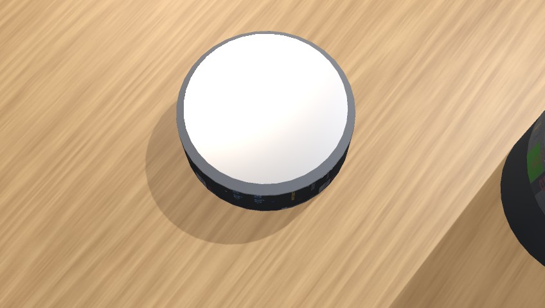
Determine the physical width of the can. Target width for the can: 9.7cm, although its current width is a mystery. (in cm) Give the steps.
Distance from the camera ≈ 33.0 cm
Edge pixels: (176, 120), (354, 120)
Span in pixels = 354 − 176 = 178 px
Focal length ≈ 710 px
True span = distance from the camera × span in pixels ÷ focal length = 33.0 × 178 ÷ 710 = 8.3 cm
